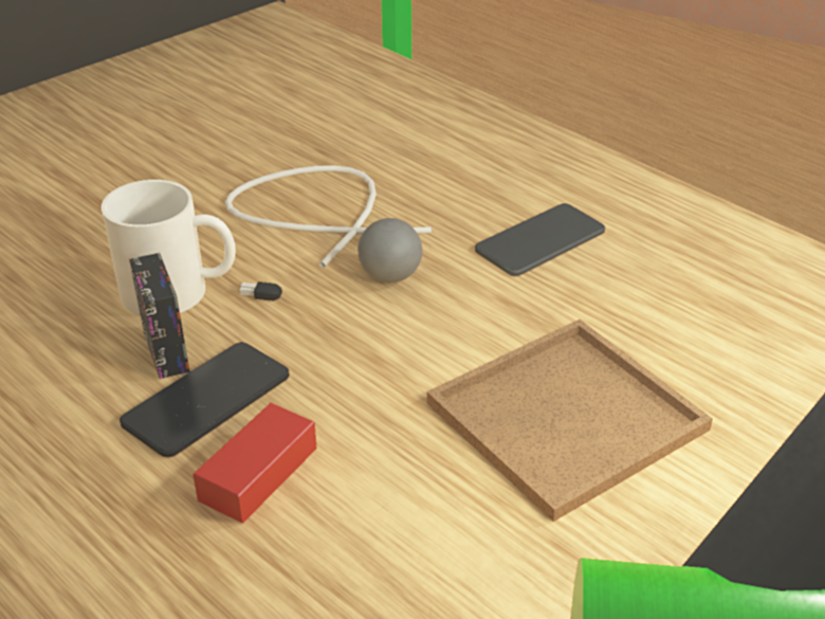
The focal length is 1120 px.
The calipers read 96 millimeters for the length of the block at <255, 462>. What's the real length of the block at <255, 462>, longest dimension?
96 millimeters.
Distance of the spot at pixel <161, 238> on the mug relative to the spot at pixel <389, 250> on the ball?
199 millimeters.
